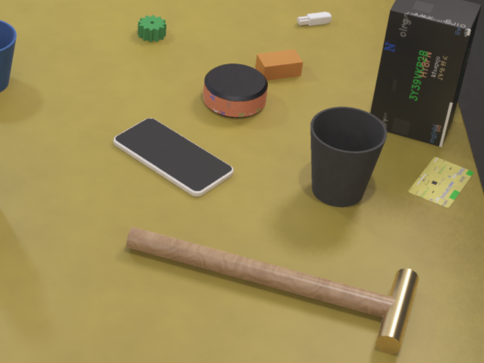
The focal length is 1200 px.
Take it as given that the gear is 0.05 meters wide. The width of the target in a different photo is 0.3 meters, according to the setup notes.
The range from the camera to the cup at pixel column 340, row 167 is 1.74 meters.
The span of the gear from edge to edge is 0.05 meters.
